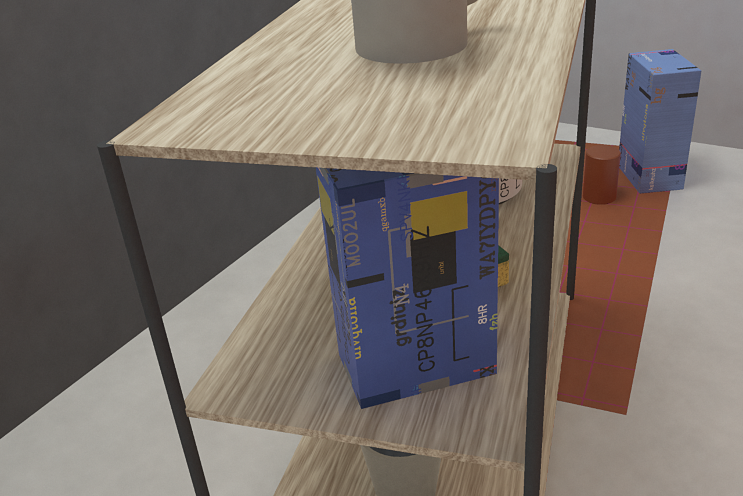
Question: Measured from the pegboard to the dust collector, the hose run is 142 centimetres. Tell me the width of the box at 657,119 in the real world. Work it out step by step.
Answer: Distance ≈ 109.5 cm
Endpoints: (622, 118), (692, 124)
Size in the image = sqrt((692 - 622)^2 + (124 - 118)^2) = 70 px
Focal length ≈ 770 px
Real size = distance * size in the image / focal length = 109.5 * 70 / 770 = 10.0 cm
